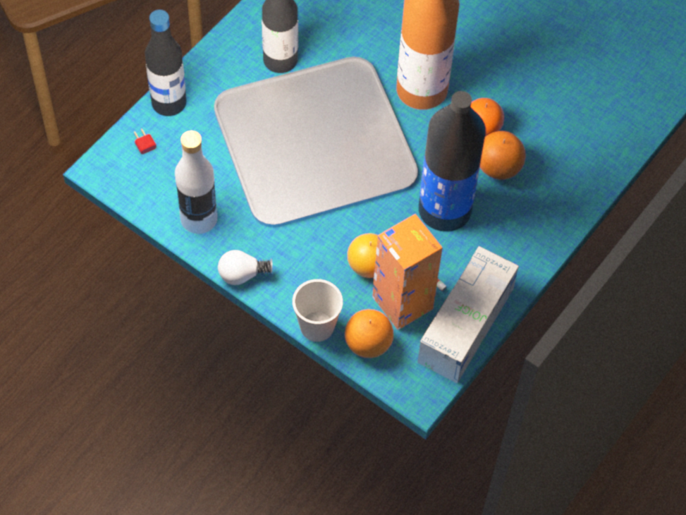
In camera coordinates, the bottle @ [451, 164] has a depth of 8.2 ft.
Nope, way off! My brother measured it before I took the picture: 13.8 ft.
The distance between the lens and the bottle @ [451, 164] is 13.8 ft.
